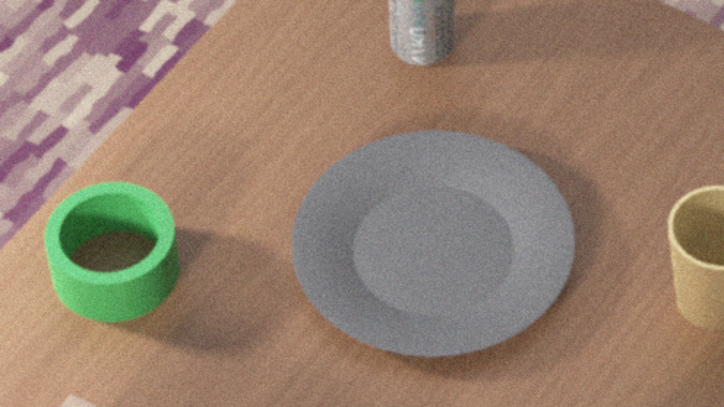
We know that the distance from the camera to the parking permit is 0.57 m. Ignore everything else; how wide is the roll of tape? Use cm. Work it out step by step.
Depth ≈ 202.5 cm
Opposite edges: (48, 262), (176, 241)
Size in the image = √((176 - 48)² + (262 - 241)²) = 130 px
Focal length ≈ 2700 px
Real size = depth · size in the image / focal length = 202.5 · 130 / 2700 = 9.8 cm
